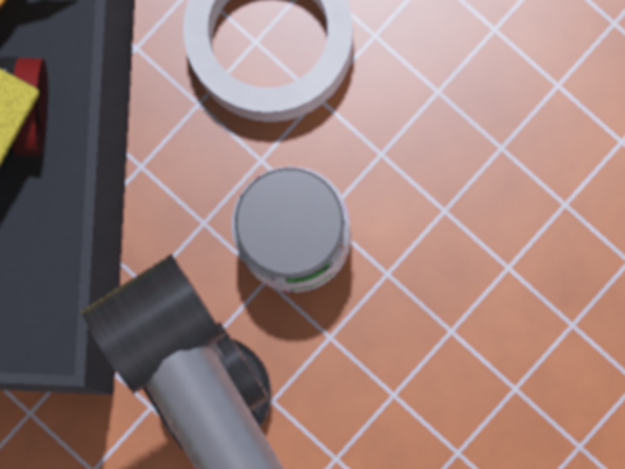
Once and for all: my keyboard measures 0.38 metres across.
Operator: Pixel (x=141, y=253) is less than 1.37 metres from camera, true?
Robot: no
